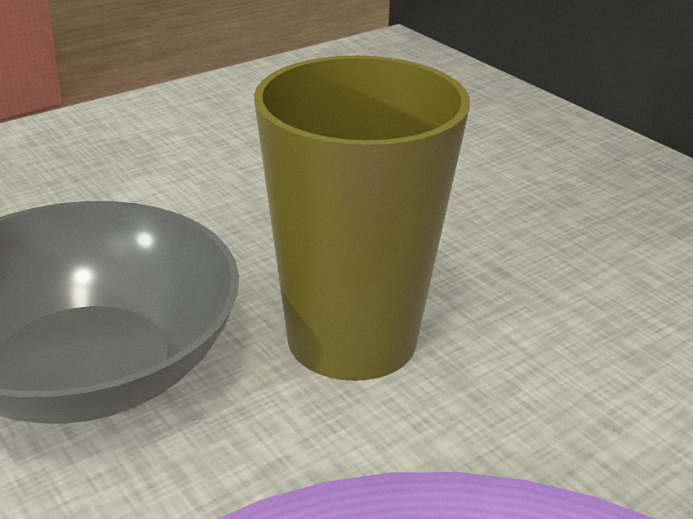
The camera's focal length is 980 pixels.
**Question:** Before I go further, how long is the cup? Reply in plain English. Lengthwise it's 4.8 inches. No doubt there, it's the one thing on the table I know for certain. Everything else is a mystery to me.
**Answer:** The longest visible dimension of the cup is 4.8 inches.

